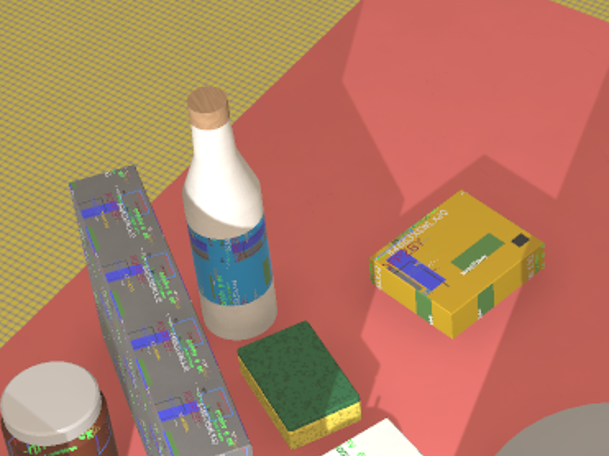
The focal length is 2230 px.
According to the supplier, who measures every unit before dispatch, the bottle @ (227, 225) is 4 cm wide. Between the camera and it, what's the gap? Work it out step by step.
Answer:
Real span = 4.0 cm, as given
Edge pixels: (185, 218), (261, 207)
Span in pixels = √((261 - 185)² + (218 - 207)²) = 77 px
Distance = focal length × real span / span in pixels = 2230 × 4.0 / 77 = 115.8 cm
